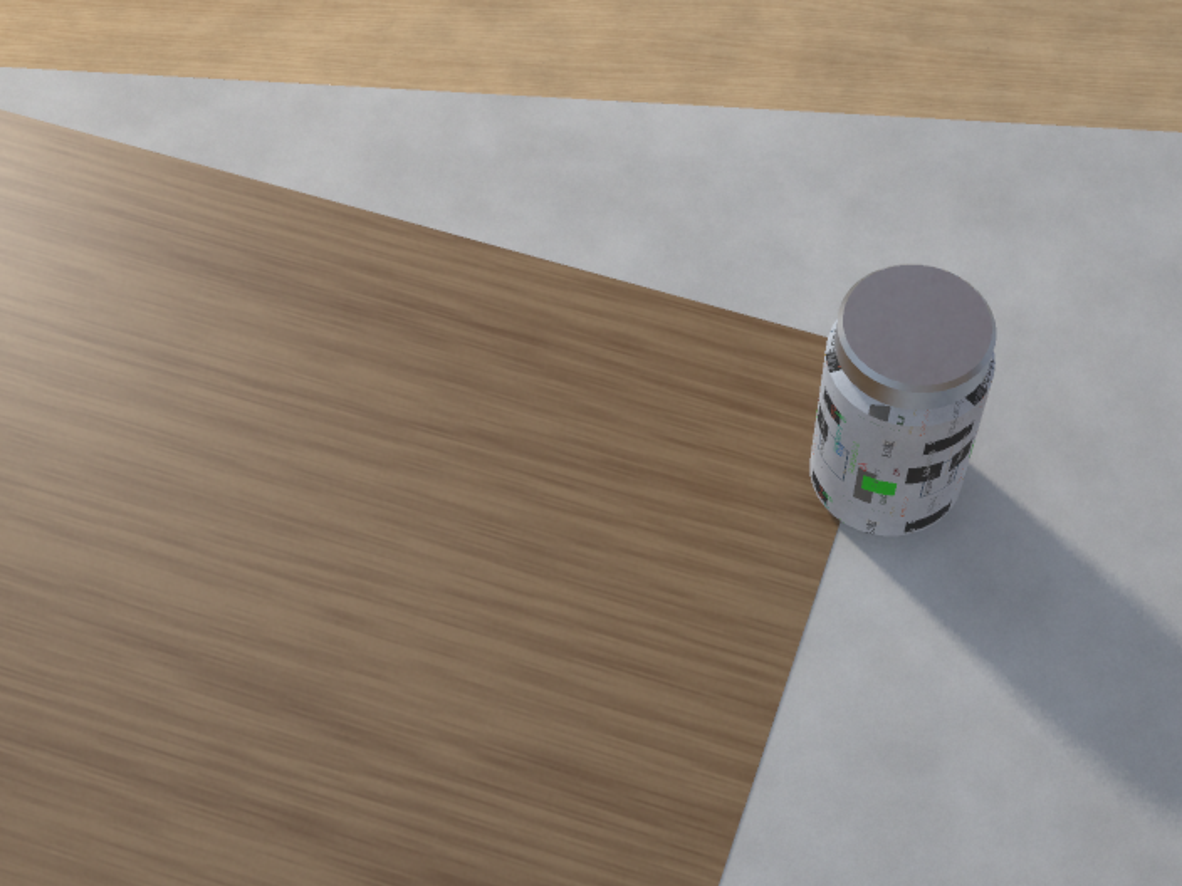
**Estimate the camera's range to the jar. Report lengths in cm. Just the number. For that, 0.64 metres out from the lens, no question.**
64

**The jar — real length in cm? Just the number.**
11.4

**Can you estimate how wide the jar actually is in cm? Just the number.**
6.2

